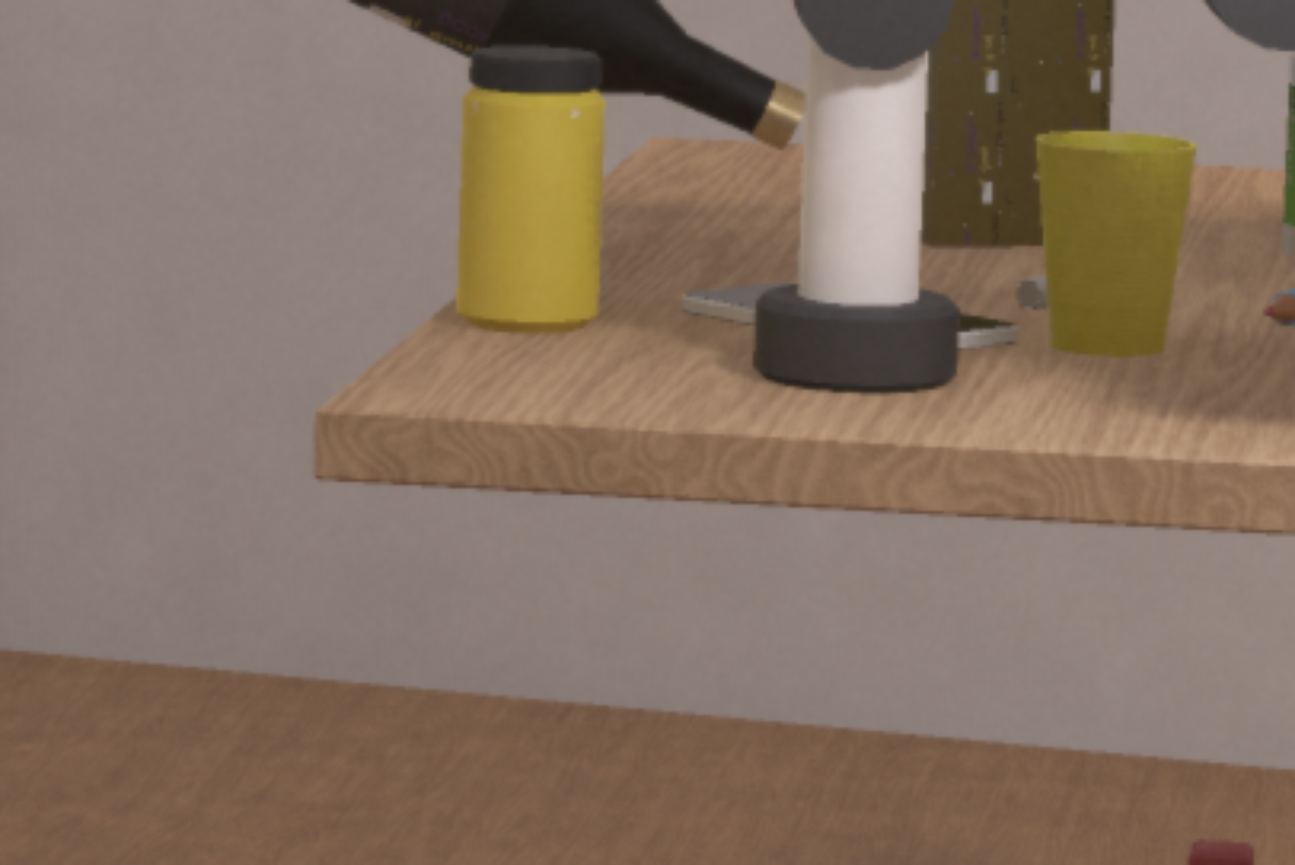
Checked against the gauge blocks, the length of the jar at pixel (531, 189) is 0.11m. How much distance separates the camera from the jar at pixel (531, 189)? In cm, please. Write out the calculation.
Physical span = 11.0 cm (from the question)
Edges: (526, 330), (536, 49)
Span in pixels = sqrt((536 - 526)^2 + (330 - 49)^2) = 281 px
Focal length ≈ 6430 px
Distance = focal length * physical span / span in pixels = 6430 * 11.0 / 281 = 251.7 cm
